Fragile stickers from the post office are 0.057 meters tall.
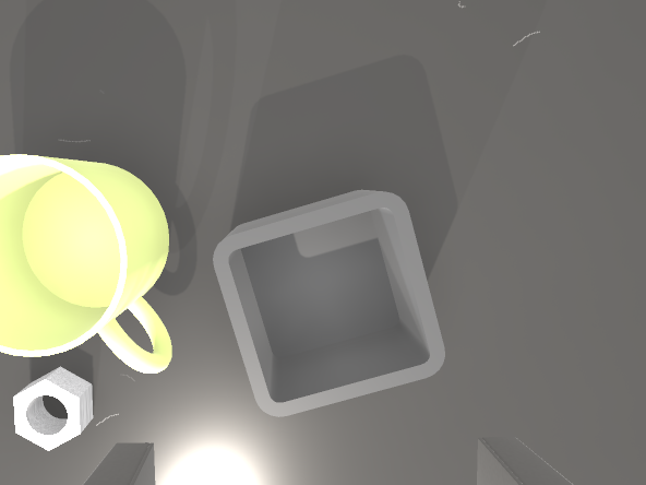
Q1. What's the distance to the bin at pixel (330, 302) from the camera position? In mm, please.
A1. 300 millimetres

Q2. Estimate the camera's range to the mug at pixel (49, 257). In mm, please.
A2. 282 millimetres

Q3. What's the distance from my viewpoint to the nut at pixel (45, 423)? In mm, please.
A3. 288 millimetres

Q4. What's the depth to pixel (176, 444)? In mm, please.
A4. 306 millimetres

